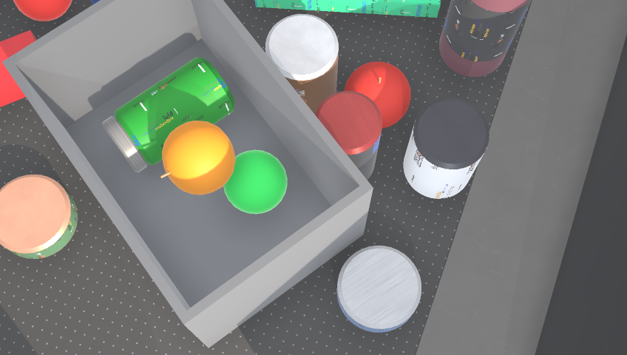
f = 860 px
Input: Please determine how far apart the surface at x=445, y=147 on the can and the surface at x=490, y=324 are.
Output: ~812 millimeters
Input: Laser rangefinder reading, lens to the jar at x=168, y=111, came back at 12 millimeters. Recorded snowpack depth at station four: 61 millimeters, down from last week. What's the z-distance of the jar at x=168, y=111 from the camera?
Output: I think there's been a mix-up: it looks like 878 millimeters, not 12 millimeters.
